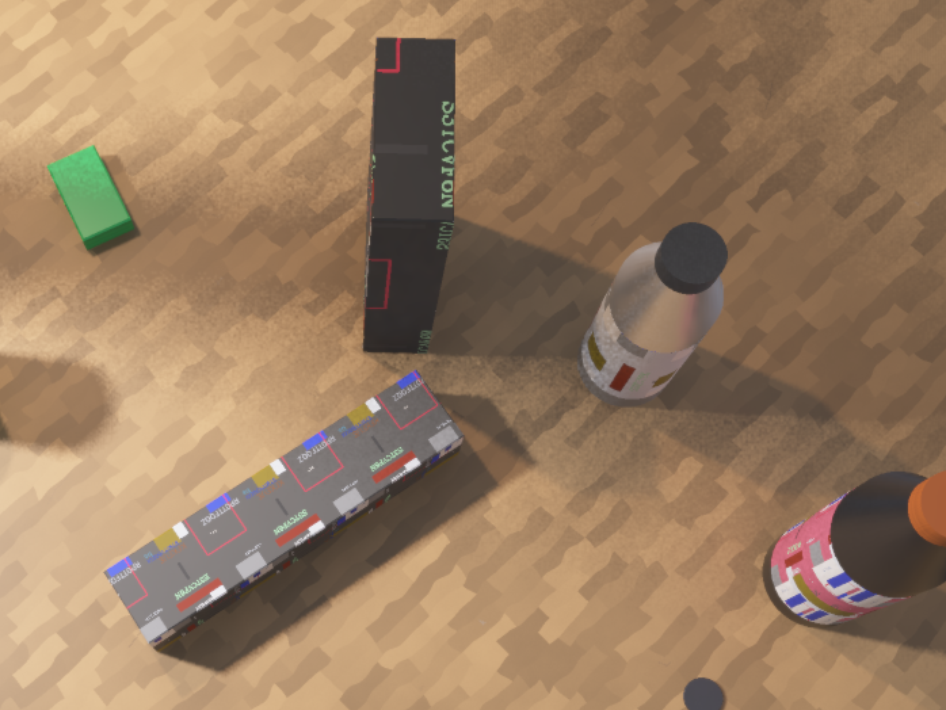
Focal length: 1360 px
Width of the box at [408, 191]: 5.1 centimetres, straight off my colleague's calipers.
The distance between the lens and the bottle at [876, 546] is 81.3 centimetres.
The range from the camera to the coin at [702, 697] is 96.7 centimetres.
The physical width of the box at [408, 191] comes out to 5.1 centimetres.
